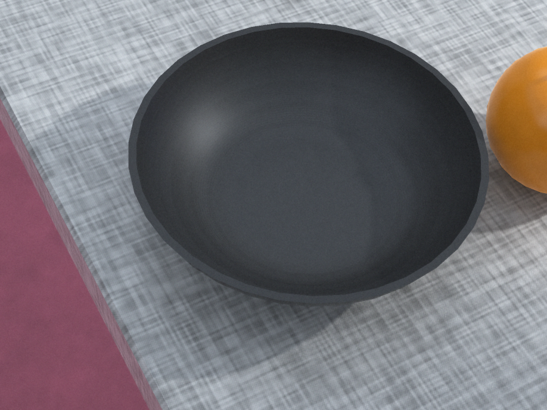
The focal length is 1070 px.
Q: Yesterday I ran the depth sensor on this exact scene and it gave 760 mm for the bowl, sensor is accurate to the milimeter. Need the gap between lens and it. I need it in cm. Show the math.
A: Distance from the camera = 76.0 cm (your figure)
Answer: 76.0 cm
